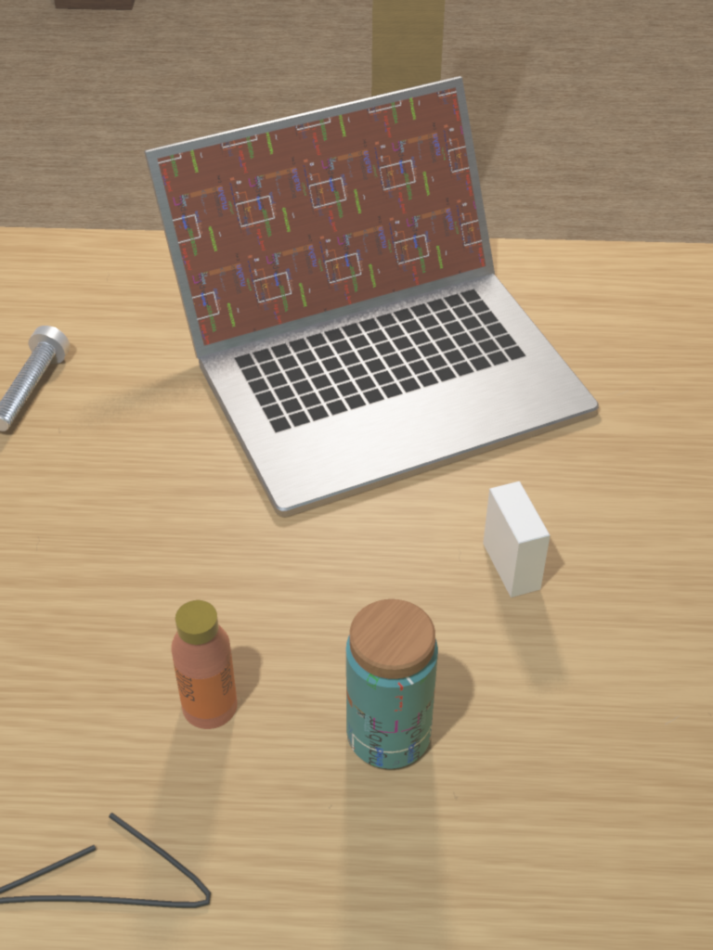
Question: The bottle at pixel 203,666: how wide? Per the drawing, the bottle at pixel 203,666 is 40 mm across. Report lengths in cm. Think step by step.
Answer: Real span = 4.0 cm, as given
No estimate is needed, so the answer is 4.0 cm.
